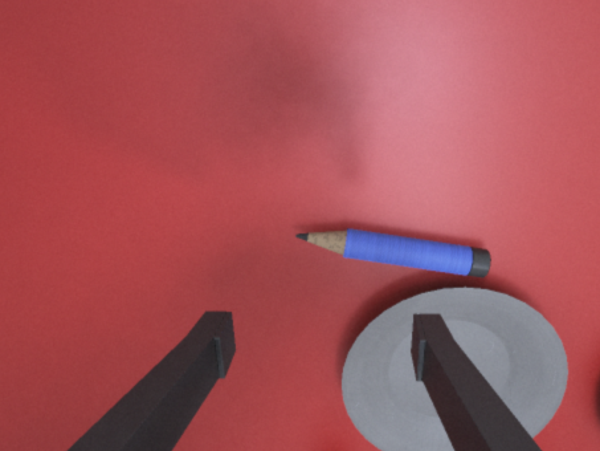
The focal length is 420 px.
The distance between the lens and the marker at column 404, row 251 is 25.2 centimetres.
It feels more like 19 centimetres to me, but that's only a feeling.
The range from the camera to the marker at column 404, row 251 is 25.2 centimetres.
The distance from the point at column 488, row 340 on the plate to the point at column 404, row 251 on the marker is 9.9 centimetres.
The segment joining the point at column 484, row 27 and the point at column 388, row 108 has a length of 6.7 centimetres.
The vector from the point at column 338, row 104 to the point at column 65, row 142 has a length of 16.9 centimetres.
